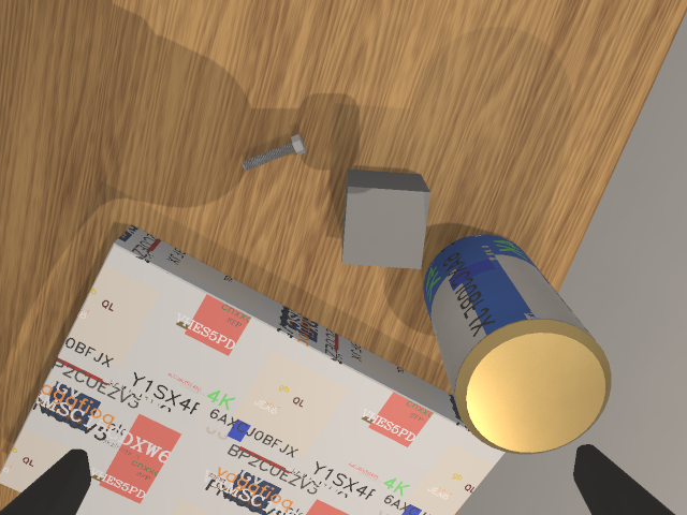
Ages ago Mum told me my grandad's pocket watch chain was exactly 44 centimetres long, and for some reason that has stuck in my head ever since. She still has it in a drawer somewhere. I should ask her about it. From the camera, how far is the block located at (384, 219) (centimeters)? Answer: 32.9
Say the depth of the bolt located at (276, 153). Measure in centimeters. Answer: 35.2
